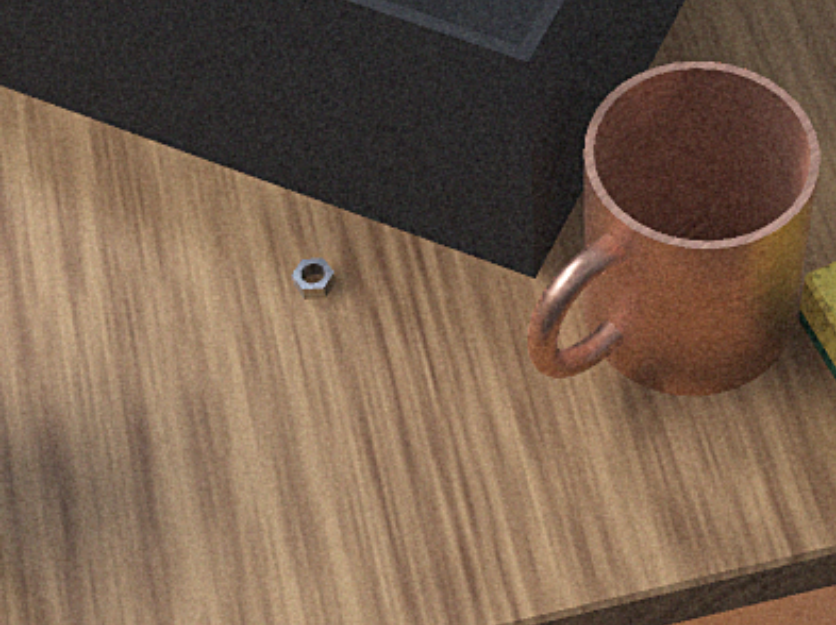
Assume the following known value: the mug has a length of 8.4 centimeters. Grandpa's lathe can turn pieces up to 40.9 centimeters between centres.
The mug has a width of 5.3 centimeters.
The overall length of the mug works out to 8.4 centimeters.
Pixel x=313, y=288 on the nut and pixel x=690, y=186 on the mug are 10.2 centimeters apart.
